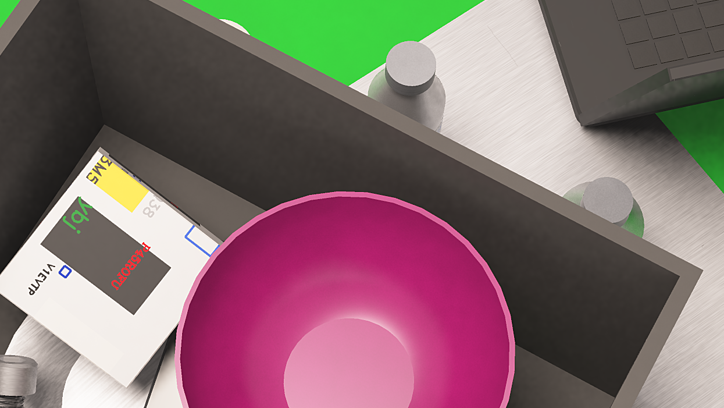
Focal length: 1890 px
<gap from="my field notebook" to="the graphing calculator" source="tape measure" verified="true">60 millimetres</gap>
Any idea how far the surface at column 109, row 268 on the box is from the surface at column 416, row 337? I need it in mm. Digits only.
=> 191
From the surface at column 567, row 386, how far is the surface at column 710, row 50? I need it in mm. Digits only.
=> 260
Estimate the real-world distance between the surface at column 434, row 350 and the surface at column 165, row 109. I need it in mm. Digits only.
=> 242
